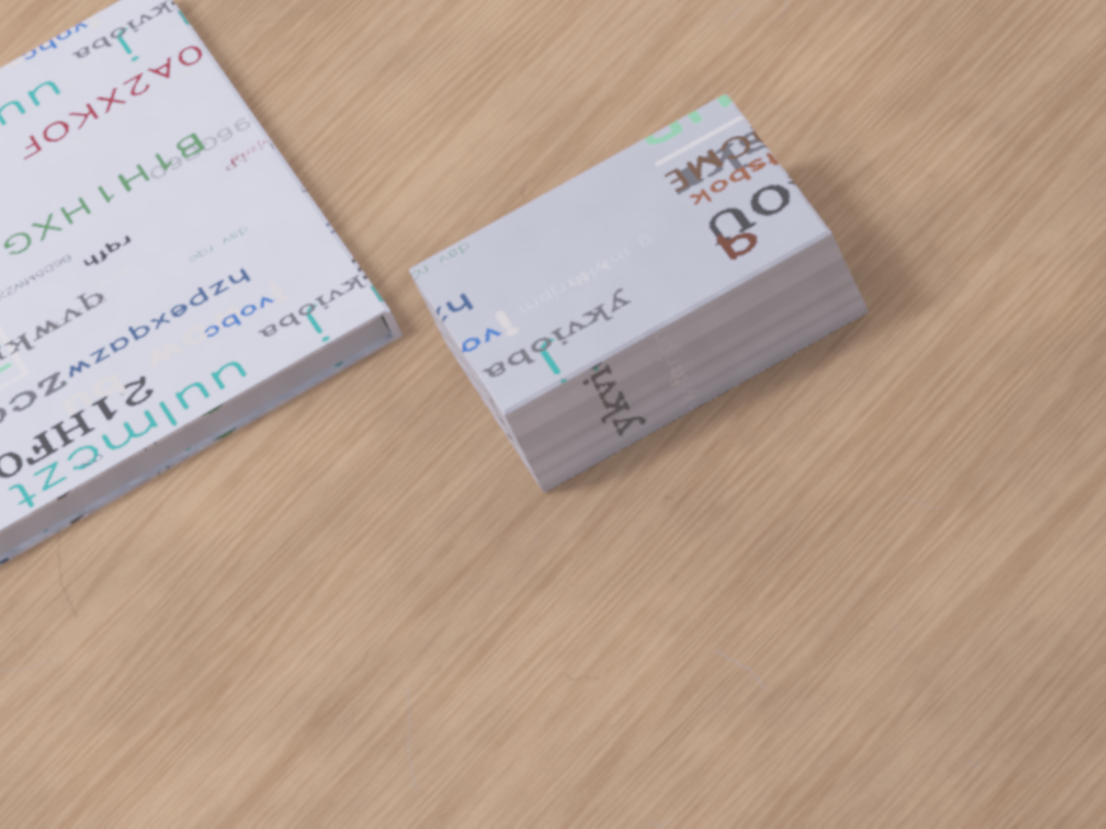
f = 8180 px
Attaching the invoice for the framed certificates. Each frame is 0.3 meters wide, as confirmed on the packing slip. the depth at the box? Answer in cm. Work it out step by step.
Actual size ≈ 8.8 cm
Endpoints: (473, 383), (804, 198)
Size in the image = √((804 - 473)² + (383 - 198)²) = 379 px
Depth = focal length × actual size / size in the image = 8180 × 8.8 / 379 = 189.9 cm
